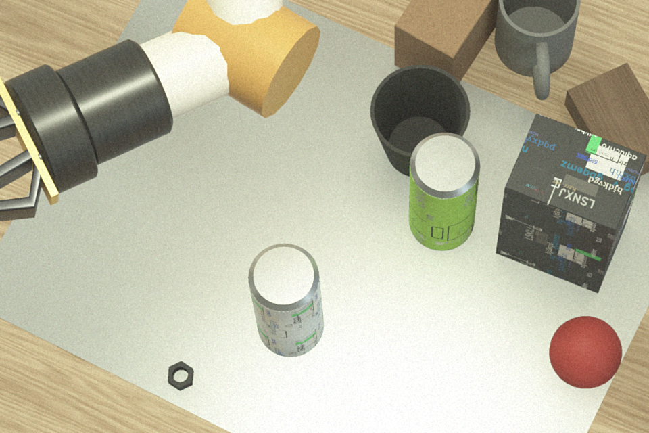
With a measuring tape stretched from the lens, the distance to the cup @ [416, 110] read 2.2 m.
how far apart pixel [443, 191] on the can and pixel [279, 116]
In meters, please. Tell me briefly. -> Straight line: 0.26 m.
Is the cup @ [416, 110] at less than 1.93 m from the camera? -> No.
